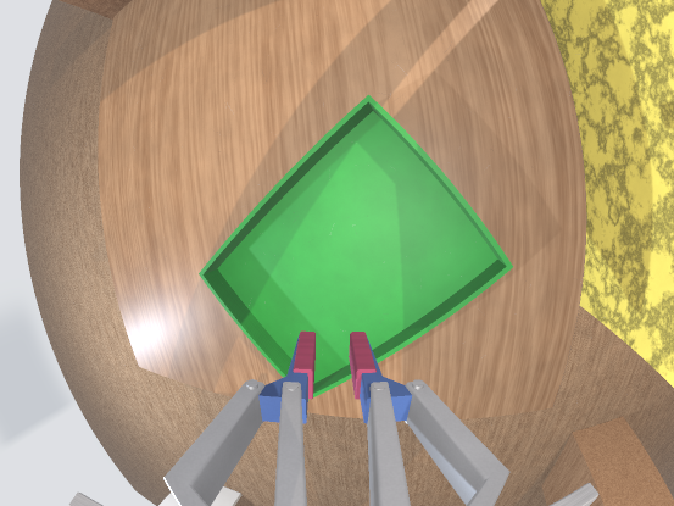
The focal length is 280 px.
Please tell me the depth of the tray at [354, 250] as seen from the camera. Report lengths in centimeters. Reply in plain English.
27.7cm from the camera.
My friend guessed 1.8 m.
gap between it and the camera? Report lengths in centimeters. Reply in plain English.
About 27.7cm from the camera.
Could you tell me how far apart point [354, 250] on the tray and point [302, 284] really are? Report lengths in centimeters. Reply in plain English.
The distance is about 6.8cm.
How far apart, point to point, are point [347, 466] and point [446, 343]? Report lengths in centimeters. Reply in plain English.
It's about 135.7cm.
